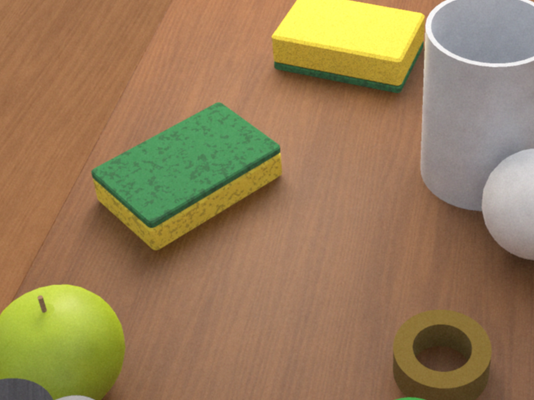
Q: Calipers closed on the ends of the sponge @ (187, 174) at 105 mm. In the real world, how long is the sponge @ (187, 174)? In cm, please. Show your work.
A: True size = 10.5 cm (as stated)
There's nothing to calculate: the length is 10.5 cm.
